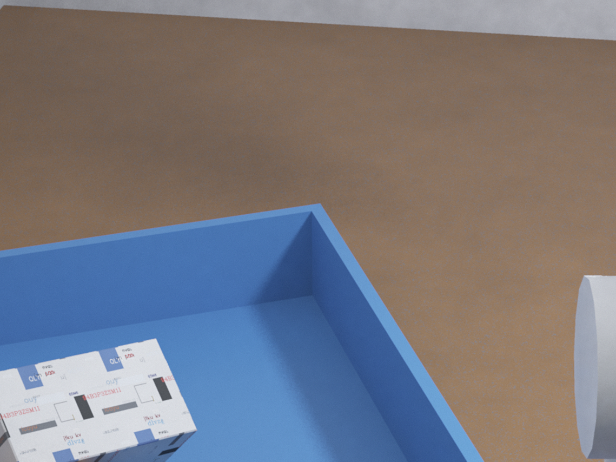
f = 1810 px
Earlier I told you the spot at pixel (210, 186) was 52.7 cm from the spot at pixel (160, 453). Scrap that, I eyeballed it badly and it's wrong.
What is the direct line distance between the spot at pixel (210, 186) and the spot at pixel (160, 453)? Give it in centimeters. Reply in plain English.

It's about 44.3 cm.

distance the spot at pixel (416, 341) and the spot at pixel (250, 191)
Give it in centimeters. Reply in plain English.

About 26.5 cm, straight-line.

